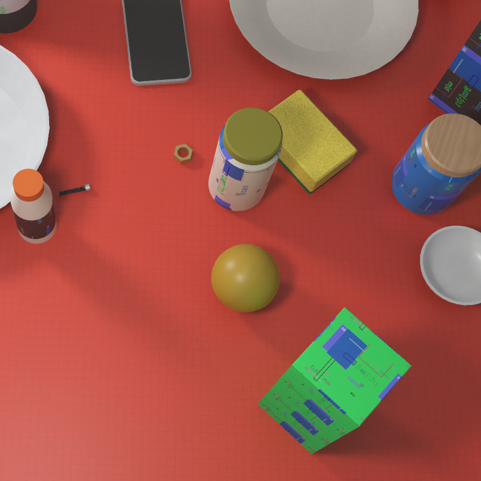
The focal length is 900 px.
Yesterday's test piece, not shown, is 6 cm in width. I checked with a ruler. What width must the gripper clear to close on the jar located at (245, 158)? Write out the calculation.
Depth ~ 91.4 cm
Opposite edges: (216, 149), (273, 168)
Apparent span = sqrt((273 - 216)**2 + (168 - 149)**2) = 60 px
Physical span = depth * apparent span / focal length = 91.4 * 60 / 900 = 6.1 cm
